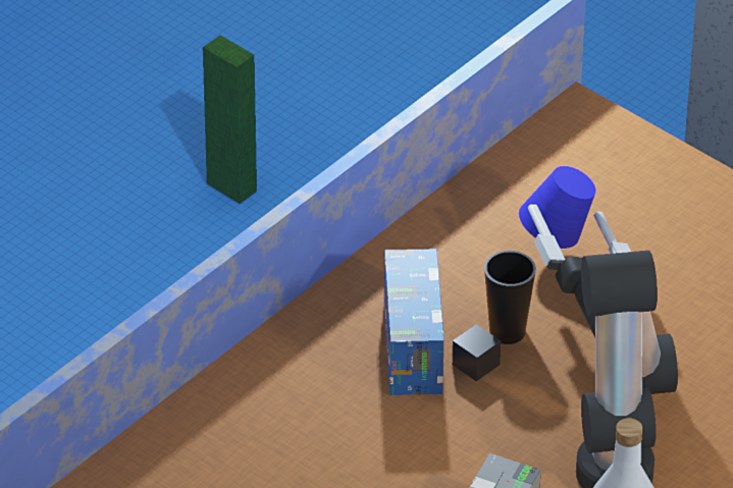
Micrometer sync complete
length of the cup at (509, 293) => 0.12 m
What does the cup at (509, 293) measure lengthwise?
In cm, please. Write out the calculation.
Physical span = 12.0 cm (as stated)
There's nothing to calculate: the length is 12.0 cm.
